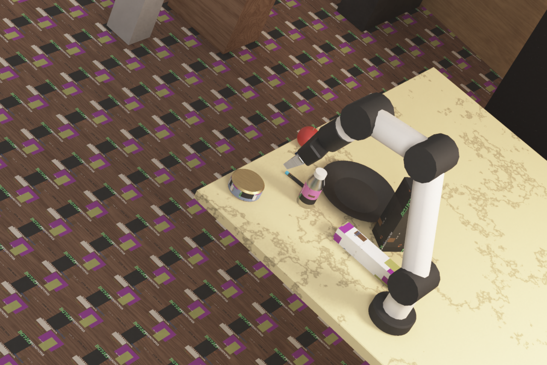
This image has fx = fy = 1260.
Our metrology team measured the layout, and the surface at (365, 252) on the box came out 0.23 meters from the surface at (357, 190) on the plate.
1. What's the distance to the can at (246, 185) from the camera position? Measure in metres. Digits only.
2.74
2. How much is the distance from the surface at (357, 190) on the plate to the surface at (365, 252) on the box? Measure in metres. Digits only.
0.23
